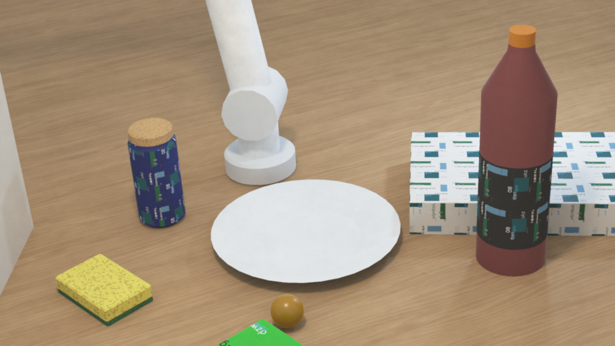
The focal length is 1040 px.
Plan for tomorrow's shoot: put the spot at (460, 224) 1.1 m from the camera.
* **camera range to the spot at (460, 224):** 1.4 m
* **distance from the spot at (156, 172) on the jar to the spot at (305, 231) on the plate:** 0.2 m
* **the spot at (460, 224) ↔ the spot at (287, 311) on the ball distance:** 0.3 m
